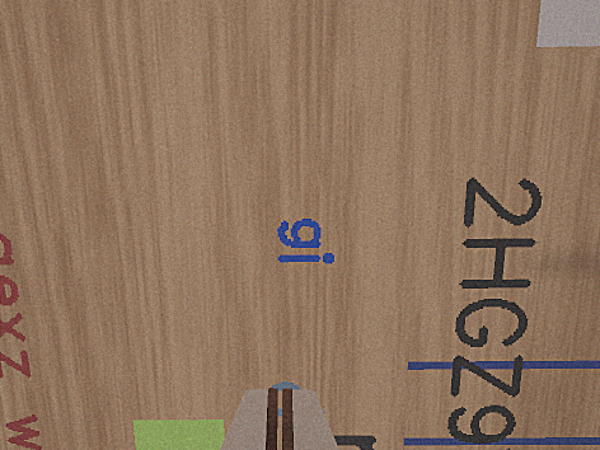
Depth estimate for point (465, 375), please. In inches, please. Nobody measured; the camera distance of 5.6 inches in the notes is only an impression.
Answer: 5.5
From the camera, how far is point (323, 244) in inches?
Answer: 5.1
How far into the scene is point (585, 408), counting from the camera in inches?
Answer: 5.7
